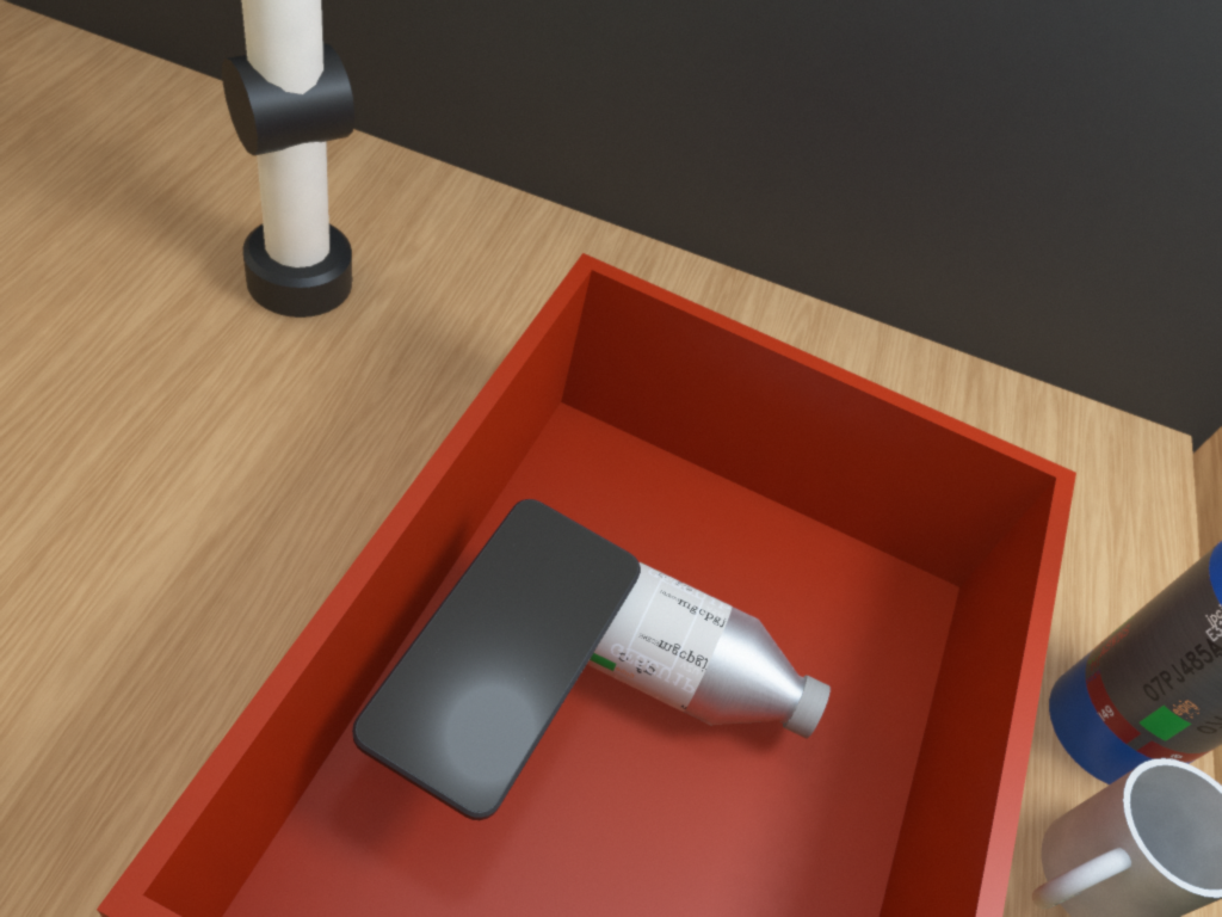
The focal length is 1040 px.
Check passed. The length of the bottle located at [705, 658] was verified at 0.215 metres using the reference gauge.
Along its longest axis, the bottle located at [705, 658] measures 0.215 metres.
